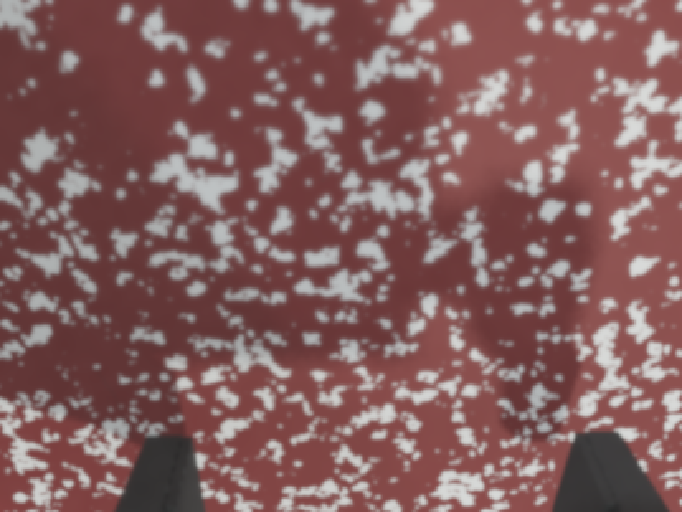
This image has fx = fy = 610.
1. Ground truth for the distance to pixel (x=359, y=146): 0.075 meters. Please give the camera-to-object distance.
0.075 meters
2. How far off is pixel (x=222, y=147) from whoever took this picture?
about 0.074 meters
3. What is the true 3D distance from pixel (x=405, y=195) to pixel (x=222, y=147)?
about 0.024 meters
